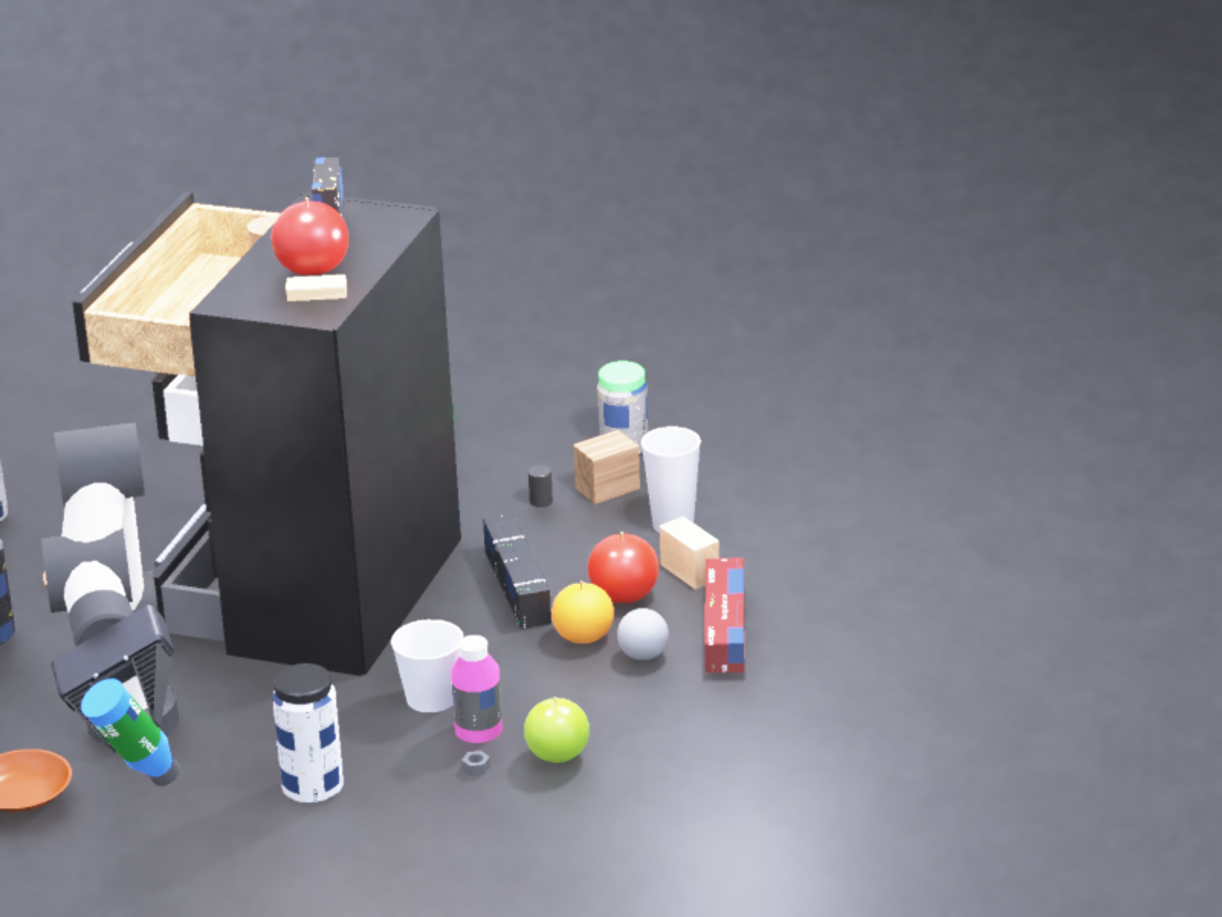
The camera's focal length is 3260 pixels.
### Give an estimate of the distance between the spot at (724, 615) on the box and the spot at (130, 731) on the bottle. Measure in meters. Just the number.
0.83

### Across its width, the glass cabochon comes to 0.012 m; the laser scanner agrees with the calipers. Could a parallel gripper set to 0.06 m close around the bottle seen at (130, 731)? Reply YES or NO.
YES

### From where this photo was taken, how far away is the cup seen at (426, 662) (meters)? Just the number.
3.53

